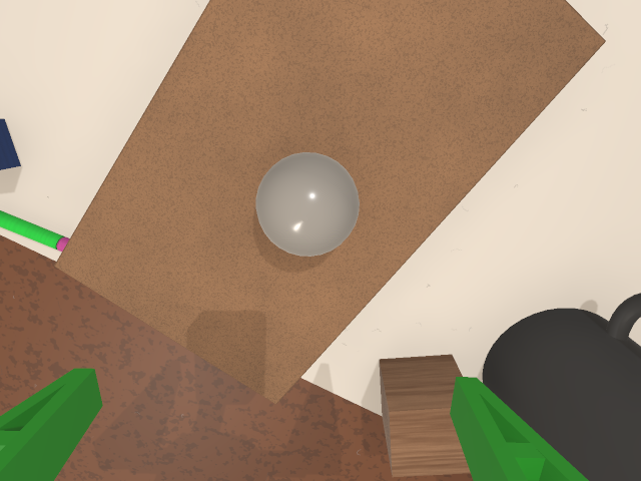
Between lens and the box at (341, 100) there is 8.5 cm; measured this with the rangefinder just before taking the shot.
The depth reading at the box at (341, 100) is 8.5 cm.
